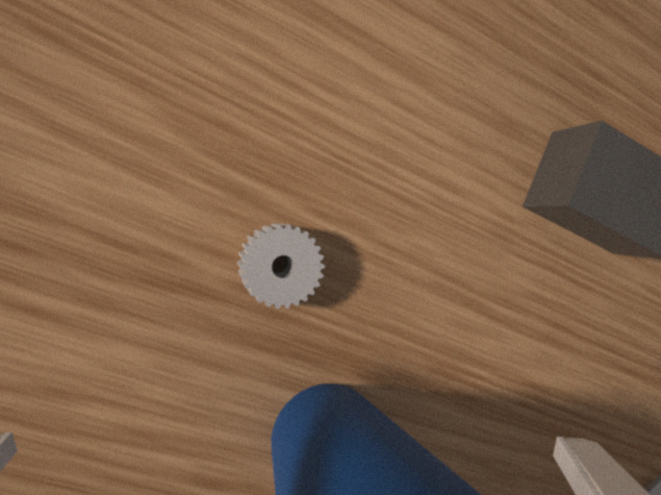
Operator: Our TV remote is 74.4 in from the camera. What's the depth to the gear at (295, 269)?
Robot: Estimated at 6.9 in.
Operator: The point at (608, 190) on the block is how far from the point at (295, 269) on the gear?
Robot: Roughly 5.3 in in a straight line.
